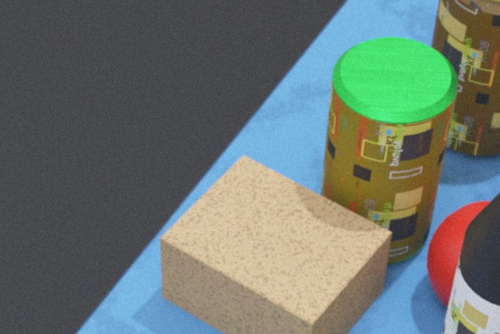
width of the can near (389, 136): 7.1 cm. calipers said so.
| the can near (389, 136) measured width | 7.1 cm |
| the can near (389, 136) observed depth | 76.9 cm |
